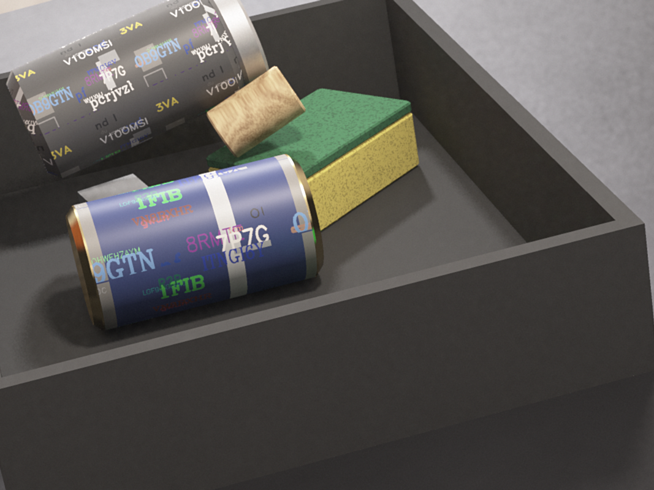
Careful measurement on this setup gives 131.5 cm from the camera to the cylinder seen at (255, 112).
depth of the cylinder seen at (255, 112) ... 131.5 cm
